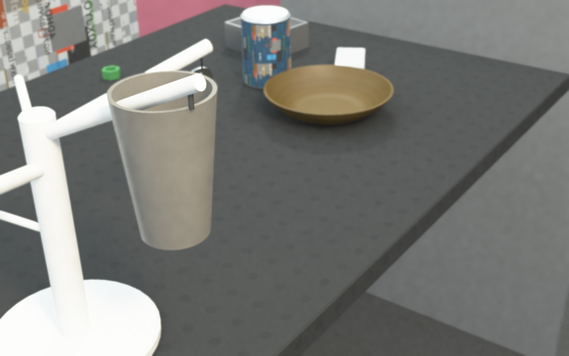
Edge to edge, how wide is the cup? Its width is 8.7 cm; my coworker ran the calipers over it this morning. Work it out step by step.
Physical size: about 8.7 cm (your figure)
No estimate is needed, so the answer is 8.7 cm.
